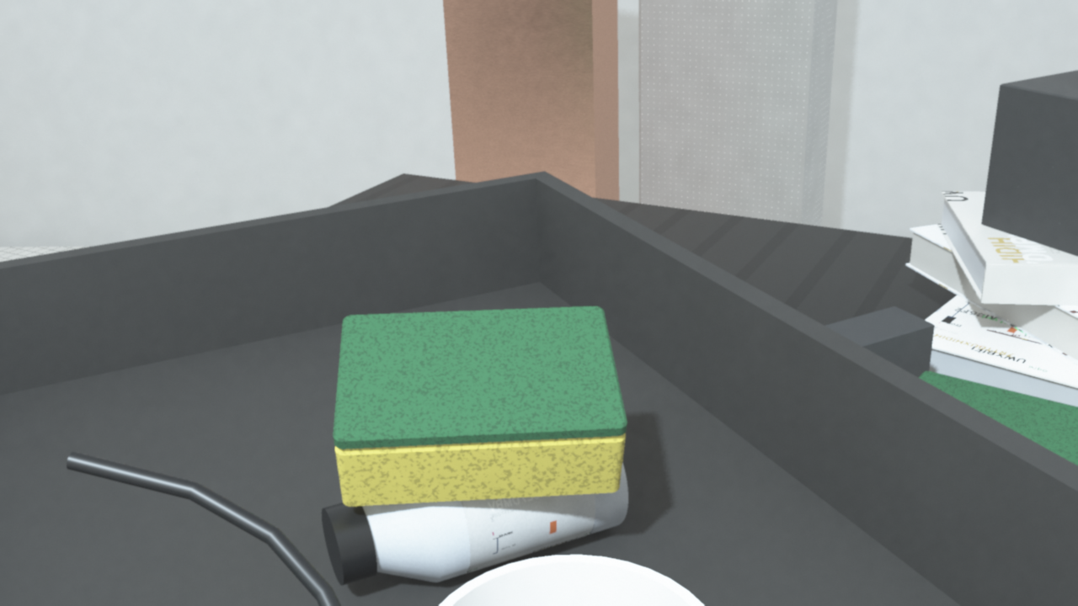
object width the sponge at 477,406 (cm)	10.2
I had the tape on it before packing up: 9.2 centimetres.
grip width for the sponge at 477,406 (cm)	9.2
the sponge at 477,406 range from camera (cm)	33.7
